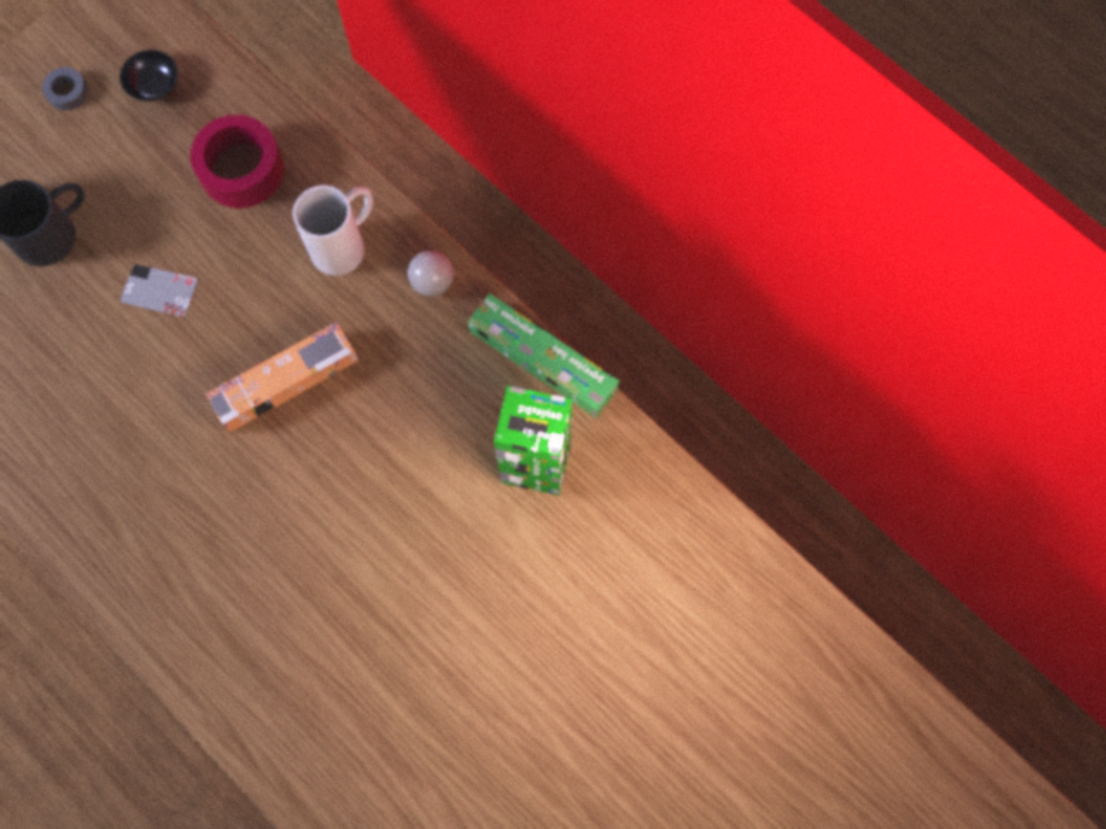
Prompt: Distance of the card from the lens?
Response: Approx. 1.62 m

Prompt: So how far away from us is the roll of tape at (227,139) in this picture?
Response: Approx. 1.65 m

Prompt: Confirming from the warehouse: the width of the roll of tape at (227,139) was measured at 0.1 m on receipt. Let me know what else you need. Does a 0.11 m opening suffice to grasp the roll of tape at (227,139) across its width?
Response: Yes

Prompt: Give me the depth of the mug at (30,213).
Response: Approx. 1.5 m

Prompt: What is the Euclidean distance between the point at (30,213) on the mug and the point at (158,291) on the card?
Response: Approx. 0.19 m

